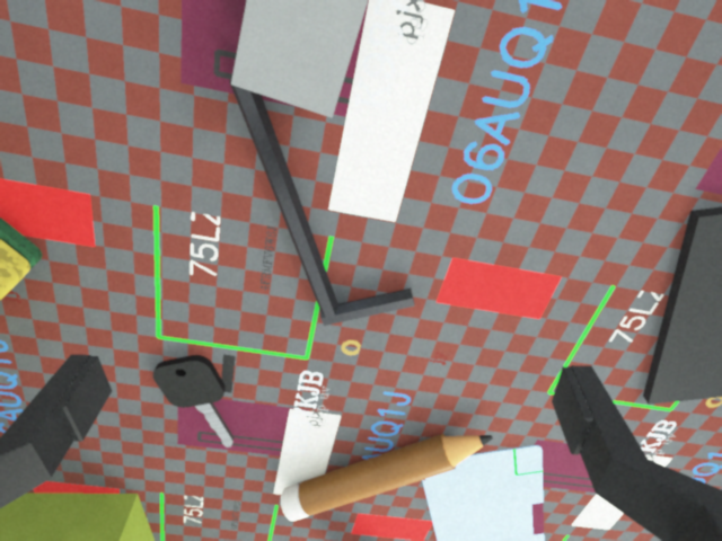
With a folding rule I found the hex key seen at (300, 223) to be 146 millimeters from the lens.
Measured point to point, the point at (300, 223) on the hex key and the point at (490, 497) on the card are 169 millimeters apart.
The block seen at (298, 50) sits 102 millimeters from the camera.
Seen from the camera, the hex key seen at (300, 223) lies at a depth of 146 millimeters.
